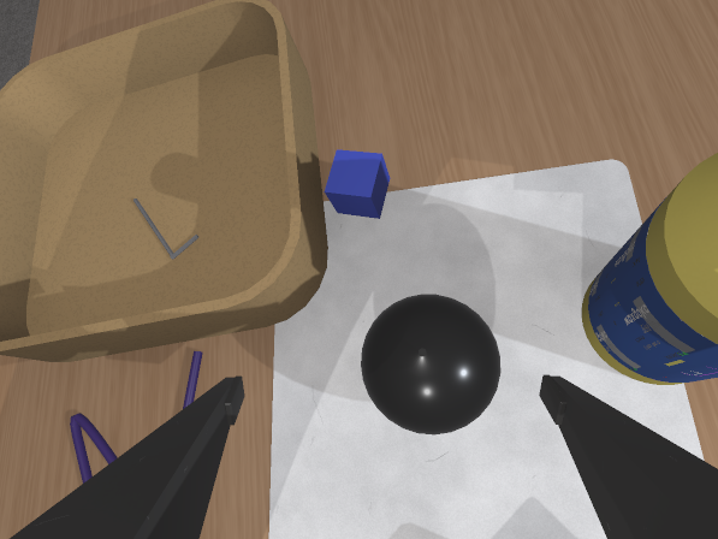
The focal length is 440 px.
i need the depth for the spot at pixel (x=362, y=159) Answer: About 26.7 cm
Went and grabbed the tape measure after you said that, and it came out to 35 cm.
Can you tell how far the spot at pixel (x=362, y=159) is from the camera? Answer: 35 cm
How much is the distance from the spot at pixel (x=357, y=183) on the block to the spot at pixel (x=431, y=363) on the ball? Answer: About 16.2 cm
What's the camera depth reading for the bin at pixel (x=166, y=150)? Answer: About 44.8 cm
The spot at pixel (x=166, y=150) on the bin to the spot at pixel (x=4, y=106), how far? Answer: About 16.6 cm
